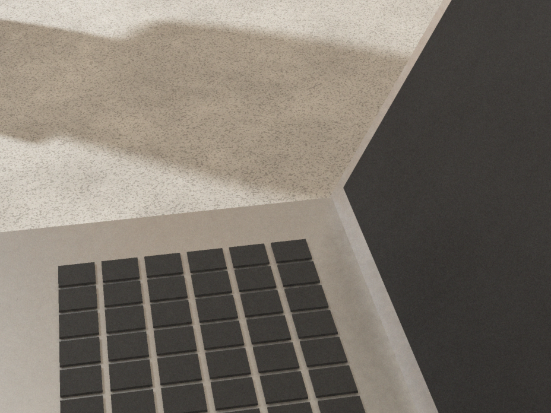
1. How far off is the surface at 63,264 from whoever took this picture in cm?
55.1
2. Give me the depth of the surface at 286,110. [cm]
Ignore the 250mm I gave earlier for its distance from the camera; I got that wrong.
70.7
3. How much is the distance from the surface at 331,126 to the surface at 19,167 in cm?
17
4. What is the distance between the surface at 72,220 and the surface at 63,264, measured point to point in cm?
6
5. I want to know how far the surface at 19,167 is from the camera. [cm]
65.7
